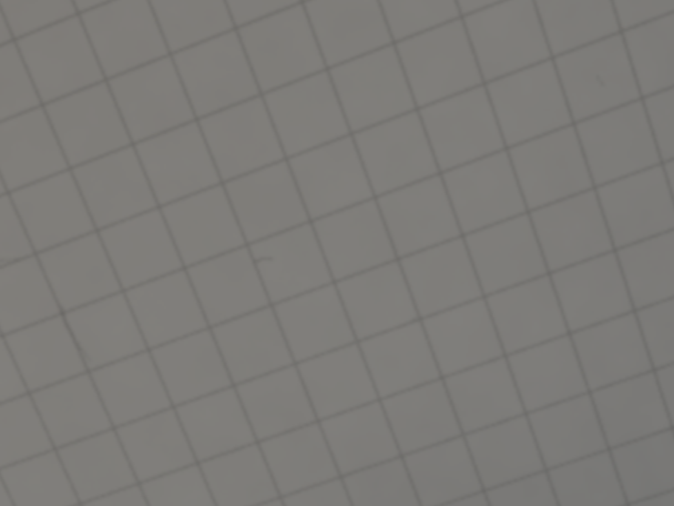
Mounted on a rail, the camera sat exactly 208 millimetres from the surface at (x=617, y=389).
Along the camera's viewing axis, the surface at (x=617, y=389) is 208 millimetres out.
